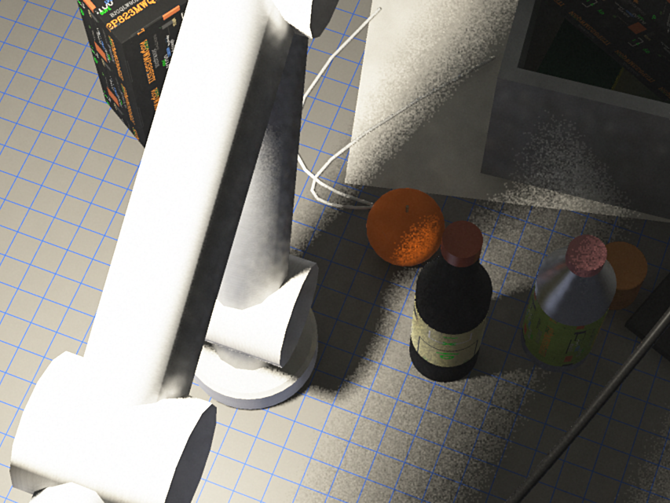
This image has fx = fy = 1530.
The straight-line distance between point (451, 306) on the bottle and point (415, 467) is 17.8 cm.
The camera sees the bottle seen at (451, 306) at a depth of 117.2 cm.
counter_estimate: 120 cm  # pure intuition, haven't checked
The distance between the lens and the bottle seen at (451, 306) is 117.2 cm.
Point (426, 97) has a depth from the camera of 142.4 cm.
